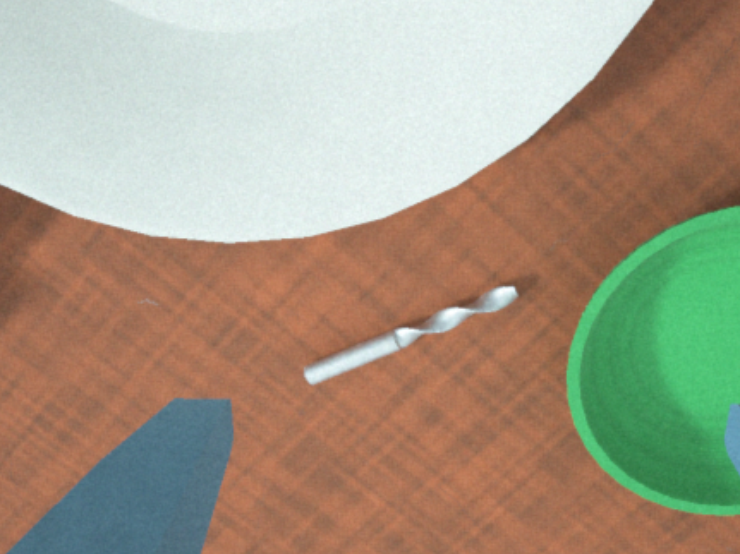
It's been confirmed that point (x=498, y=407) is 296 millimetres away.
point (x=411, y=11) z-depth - 236 millimetres
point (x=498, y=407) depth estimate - 296 millimetres
